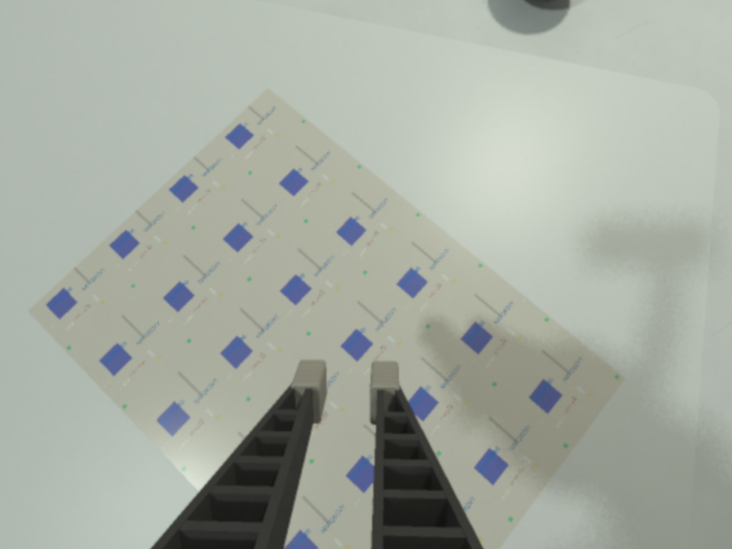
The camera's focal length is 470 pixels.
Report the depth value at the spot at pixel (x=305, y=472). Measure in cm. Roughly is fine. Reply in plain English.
Roughly 26 cm from the viewpoint.

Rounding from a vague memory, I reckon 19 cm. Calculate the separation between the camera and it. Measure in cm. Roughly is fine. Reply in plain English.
It's roughly 26 cm from the lens.

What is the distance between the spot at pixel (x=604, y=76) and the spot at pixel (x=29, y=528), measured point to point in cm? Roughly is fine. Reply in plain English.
Close to 45 cm.

